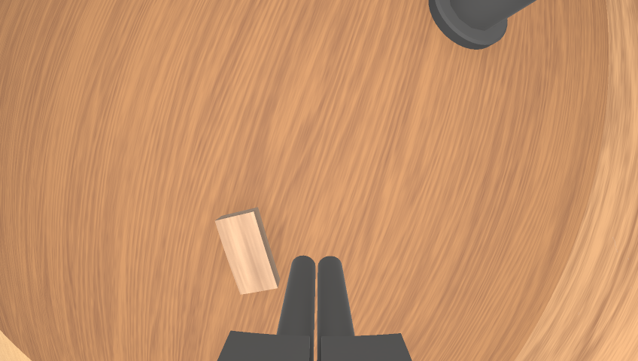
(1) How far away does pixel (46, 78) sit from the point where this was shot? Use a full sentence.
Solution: Pixel (46, 78) is at a depth of 10 inches.
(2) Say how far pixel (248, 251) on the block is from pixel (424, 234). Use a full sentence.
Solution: The direct distance between pixel (248, 251) on the block and pixel (424, 234) works out to 7 inches.
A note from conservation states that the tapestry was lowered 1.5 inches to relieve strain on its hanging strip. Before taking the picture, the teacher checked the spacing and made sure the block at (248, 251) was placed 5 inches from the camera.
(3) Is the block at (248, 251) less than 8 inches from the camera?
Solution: Yes
